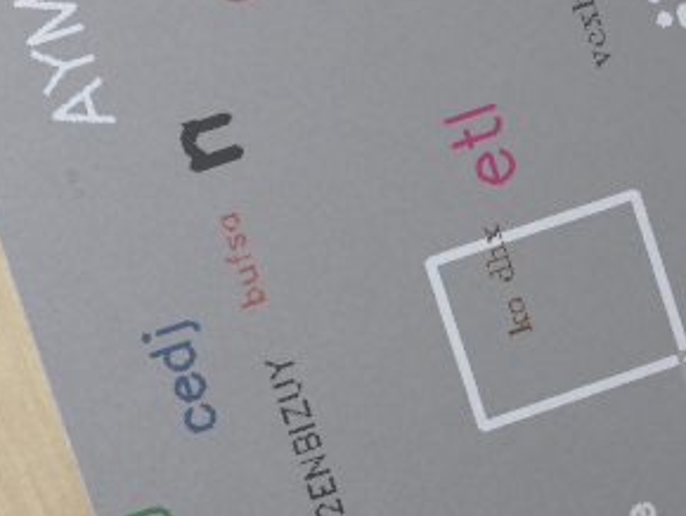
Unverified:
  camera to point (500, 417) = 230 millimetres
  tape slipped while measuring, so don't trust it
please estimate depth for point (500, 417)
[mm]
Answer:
178 millimetres
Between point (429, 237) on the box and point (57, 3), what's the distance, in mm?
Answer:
75 millimetres
